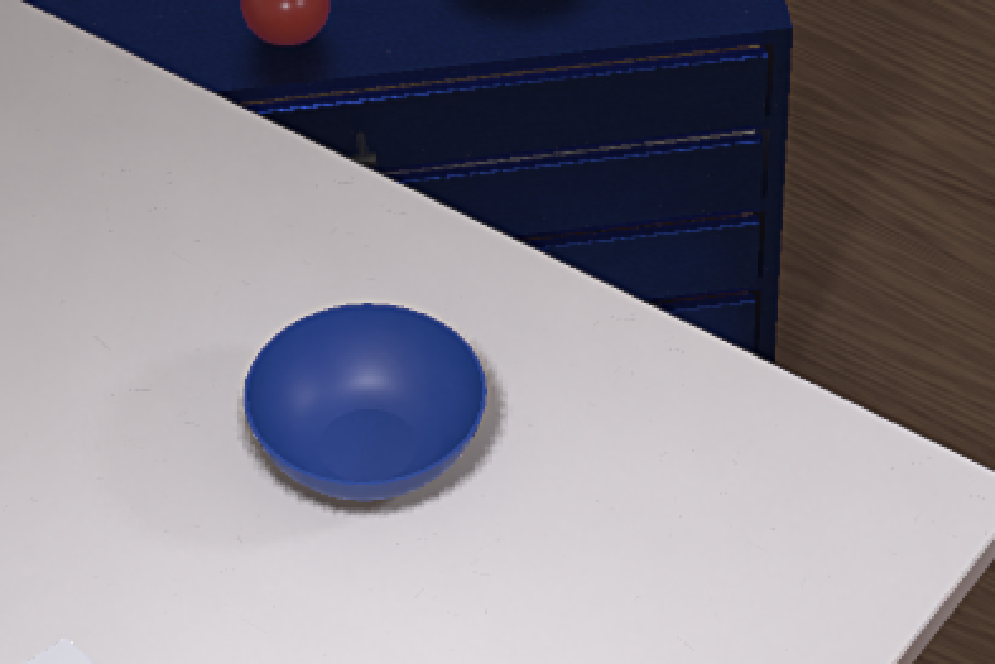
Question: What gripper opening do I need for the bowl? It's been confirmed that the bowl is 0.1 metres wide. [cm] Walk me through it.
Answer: Physical span ≈ 10.0 cm (your figure)
No estimate is needed, so the answer is 10.0 cm.
